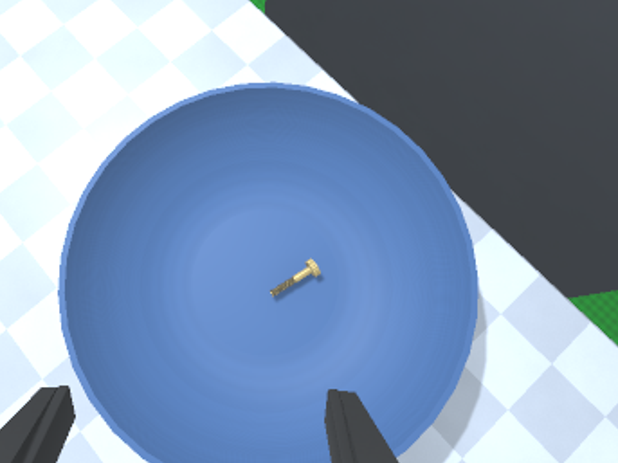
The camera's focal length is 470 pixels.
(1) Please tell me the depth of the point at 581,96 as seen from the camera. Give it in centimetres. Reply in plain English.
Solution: Measured from the camera, the point at 581,96 is 61.1 cm away.
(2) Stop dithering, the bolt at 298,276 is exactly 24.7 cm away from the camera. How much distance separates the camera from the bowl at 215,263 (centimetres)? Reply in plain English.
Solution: The bowl at 215,263 has a depth from the camera of 25 cm.
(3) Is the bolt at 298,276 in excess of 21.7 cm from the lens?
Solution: Yes
